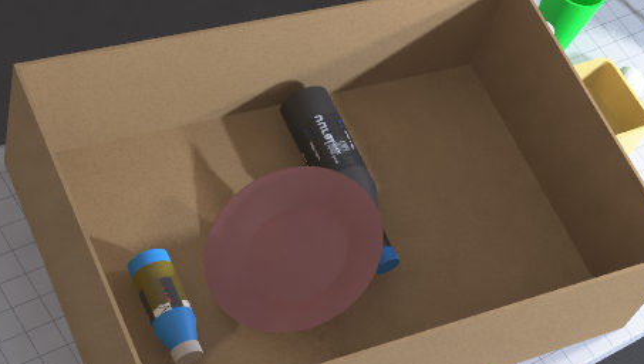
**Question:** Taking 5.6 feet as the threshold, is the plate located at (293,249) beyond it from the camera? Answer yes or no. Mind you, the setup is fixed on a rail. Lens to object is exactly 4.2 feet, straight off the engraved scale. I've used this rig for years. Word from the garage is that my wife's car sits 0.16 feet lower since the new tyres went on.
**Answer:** no

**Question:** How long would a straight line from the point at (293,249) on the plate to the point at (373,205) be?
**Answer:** It comes to 0.3 feet.

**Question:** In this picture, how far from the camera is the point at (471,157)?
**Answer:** The camera is 4.7 feet from the point at (471,157).

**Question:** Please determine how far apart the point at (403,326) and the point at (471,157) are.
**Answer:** It comes to 0.7 feet.

